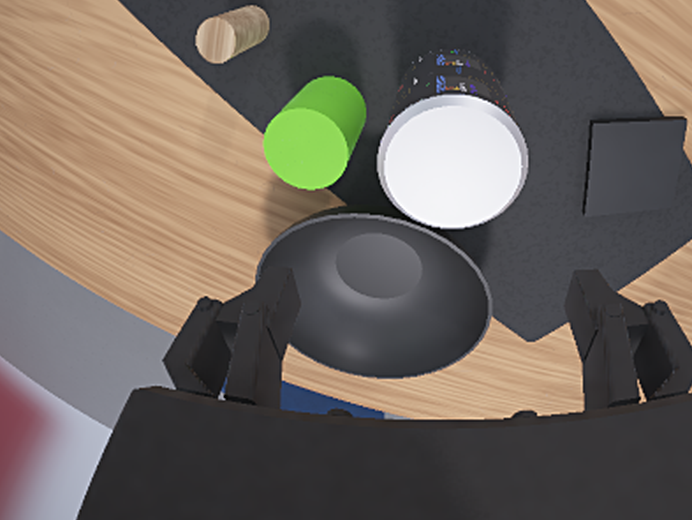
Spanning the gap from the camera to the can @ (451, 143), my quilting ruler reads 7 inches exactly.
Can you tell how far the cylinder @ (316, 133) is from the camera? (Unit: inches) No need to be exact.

9 inches

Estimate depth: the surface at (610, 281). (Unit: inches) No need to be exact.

14 inches

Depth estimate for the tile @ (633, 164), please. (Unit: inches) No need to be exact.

10 inches

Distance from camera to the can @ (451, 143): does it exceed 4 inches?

yes

